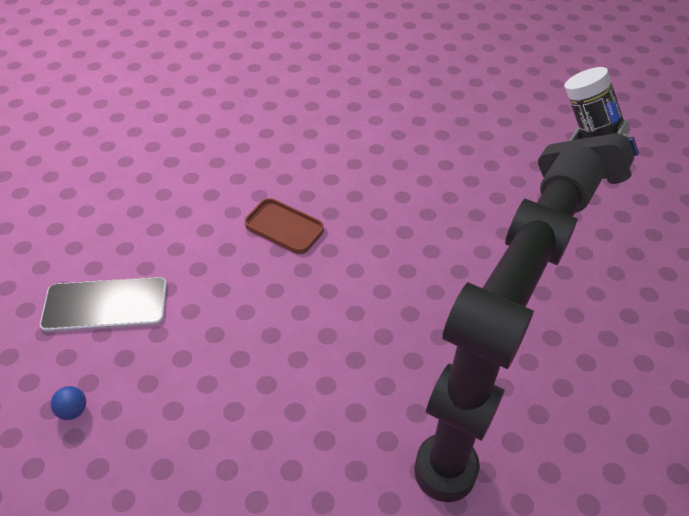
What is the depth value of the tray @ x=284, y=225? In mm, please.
Close to 1048 mm.
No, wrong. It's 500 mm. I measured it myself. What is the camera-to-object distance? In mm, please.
500 mm from the camera.
